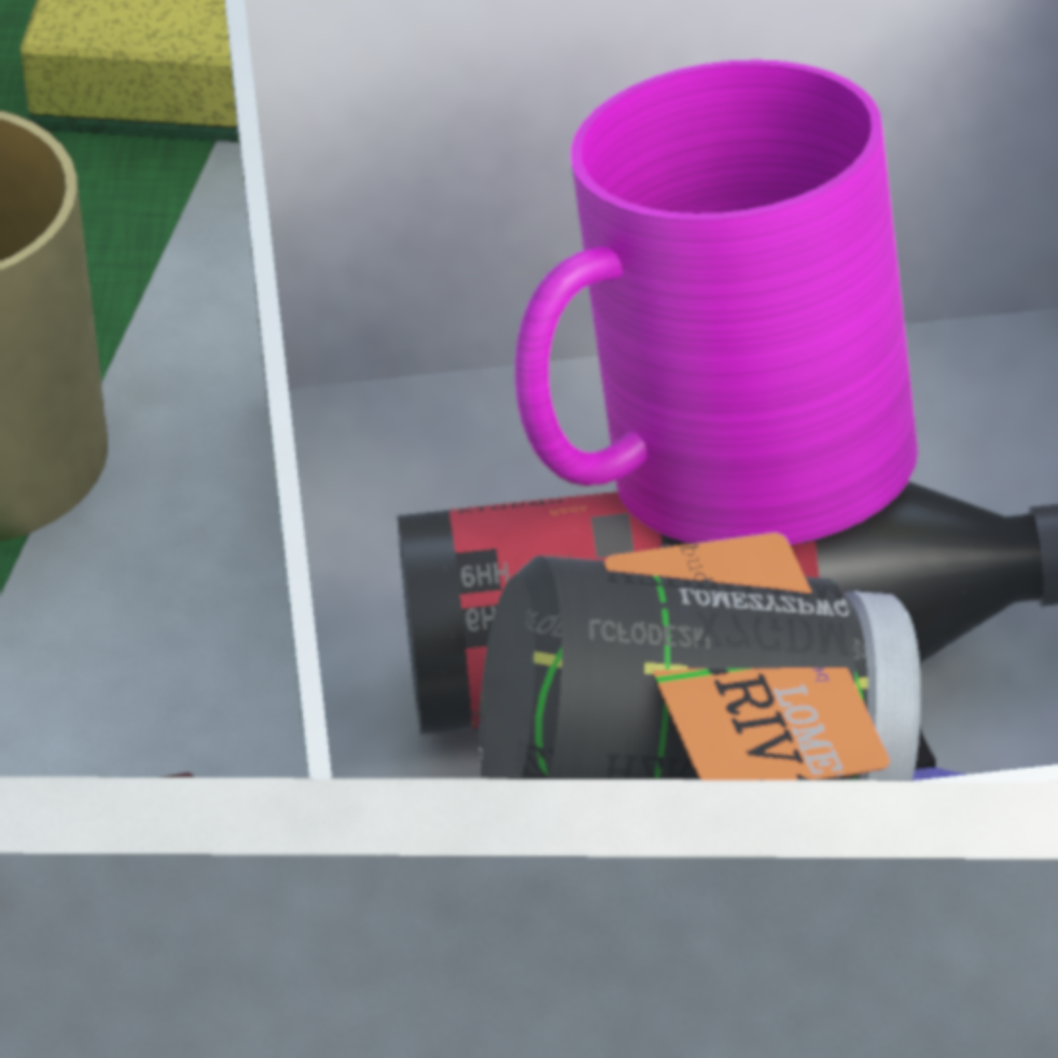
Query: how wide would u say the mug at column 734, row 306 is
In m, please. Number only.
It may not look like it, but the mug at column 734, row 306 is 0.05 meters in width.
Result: 0.05
